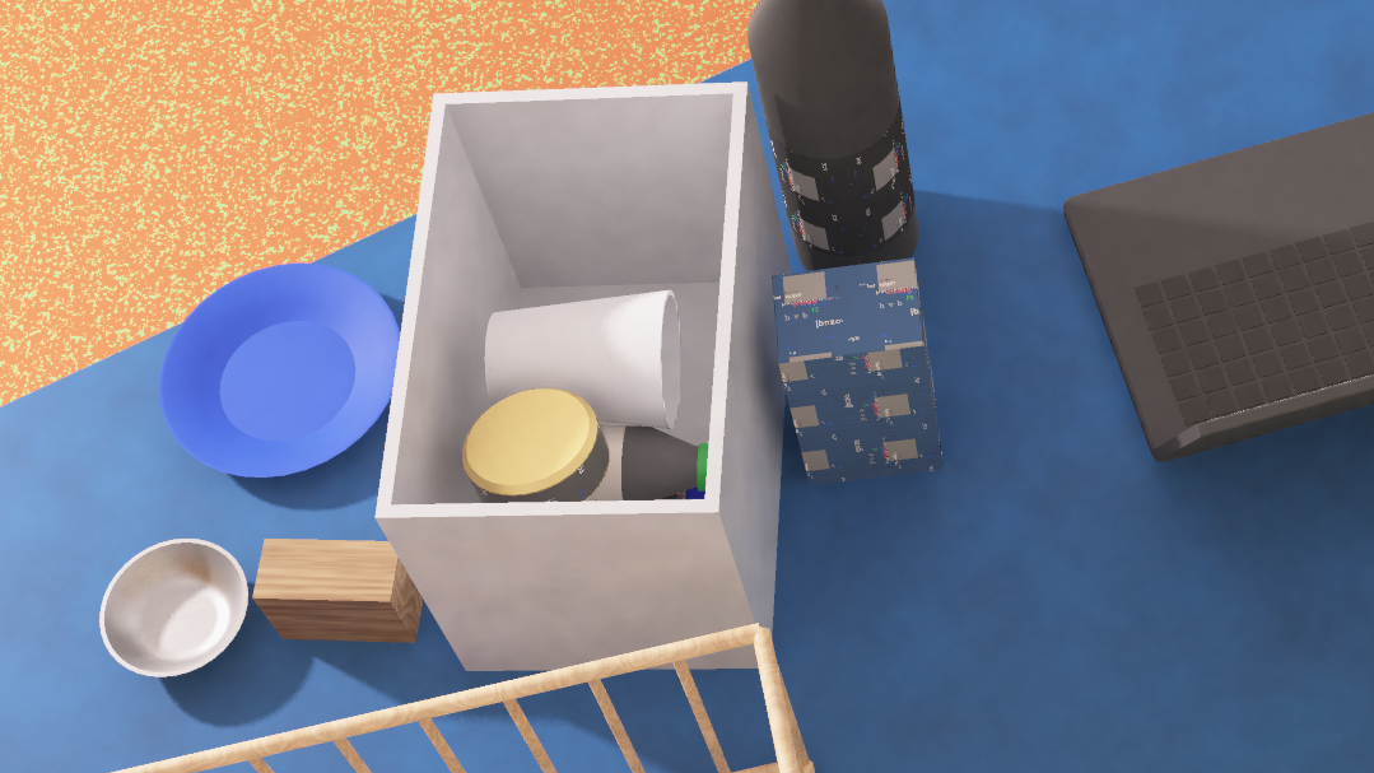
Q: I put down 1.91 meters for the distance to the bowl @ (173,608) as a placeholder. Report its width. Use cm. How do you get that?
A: Distance ≈ 167.3 cm
Edge pixels: (119, 661), (228, 552)
Size in the image = √((228 − 119)² + (661 − 552)²) = 154 px
Focal length ≈ 2530 px
Real size = distance × size in the image ÷ focal length = 167.3 × 154 ÷ 2530 = 10.2 cm
